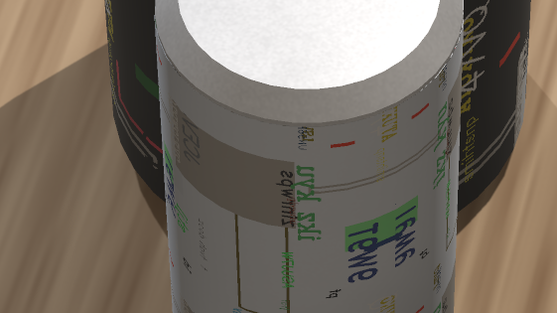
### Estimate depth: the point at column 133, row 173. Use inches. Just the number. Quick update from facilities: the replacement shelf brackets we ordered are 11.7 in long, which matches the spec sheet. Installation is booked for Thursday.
31.3

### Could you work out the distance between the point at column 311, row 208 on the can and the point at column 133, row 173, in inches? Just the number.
5.9

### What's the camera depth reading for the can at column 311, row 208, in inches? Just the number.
25.6

